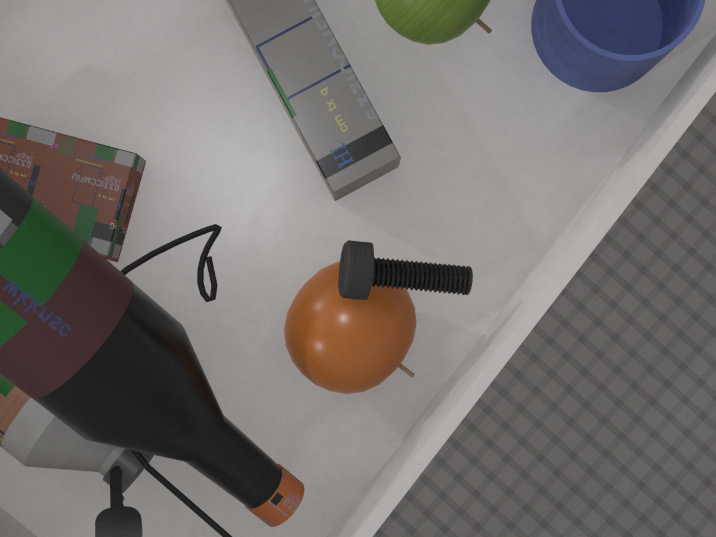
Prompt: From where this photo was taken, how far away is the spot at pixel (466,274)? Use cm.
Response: Somewhere near 59 cm.

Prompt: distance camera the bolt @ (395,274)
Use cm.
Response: Estimated at 59 cm.

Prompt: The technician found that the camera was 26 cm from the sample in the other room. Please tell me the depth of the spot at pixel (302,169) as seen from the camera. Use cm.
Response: 67 cm.

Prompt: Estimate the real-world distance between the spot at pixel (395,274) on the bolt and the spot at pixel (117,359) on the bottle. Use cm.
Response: I'd say 15 cm.

